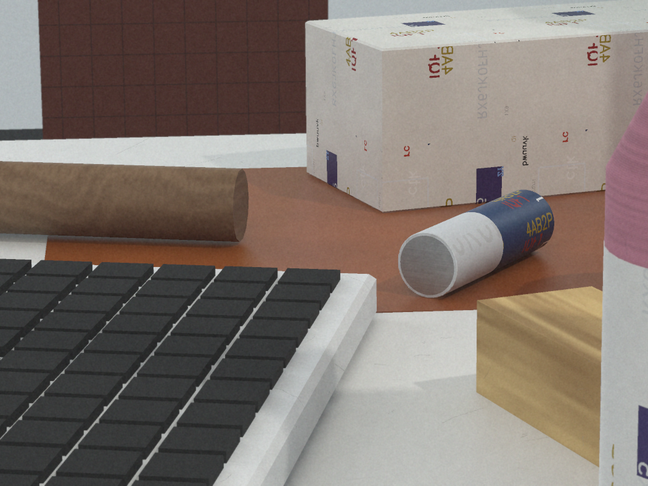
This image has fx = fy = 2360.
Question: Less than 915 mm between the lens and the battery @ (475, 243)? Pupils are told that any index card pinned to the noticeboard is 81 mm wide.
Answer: Yes

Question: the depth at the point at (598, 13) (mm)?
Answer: Approx. 910 mm

